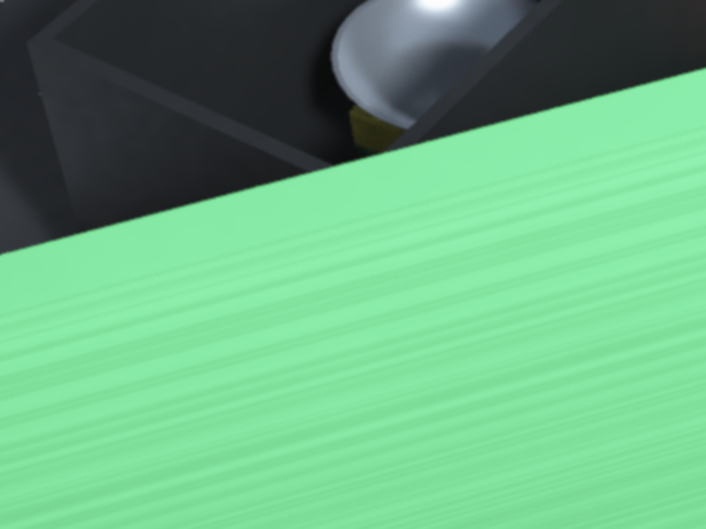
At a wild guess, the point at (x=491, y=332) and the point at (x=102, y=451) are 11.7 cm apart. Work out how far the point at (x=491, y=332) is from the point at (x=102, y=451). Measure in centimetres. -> 11 cm
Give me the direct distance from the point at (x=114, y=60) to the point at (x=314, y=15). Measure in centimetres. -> 15.8 cm
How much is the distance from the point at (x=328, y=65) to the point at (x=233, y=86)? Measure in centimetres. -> 8.2 cm
